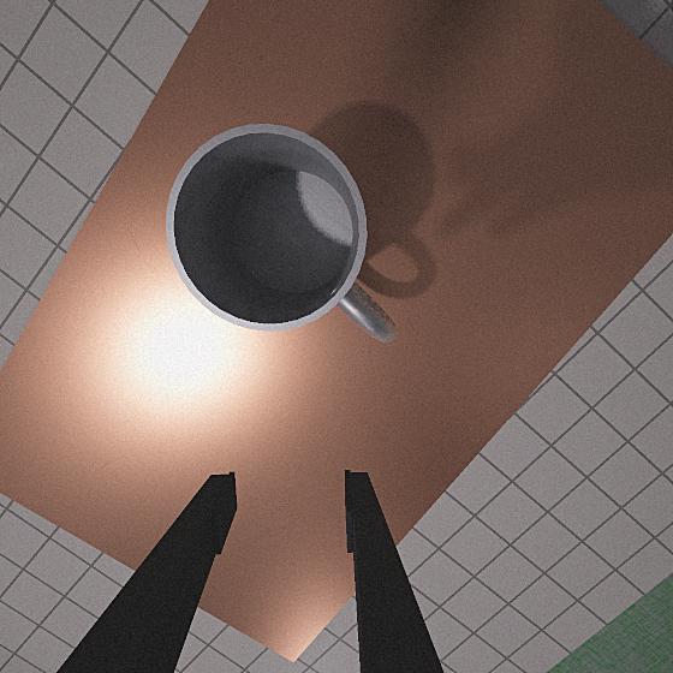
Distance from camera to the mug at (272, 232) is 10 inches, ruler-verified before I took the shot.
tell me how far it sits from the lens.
10 inches

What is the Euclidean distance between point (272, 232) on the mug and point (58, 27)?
about 6.2 inches

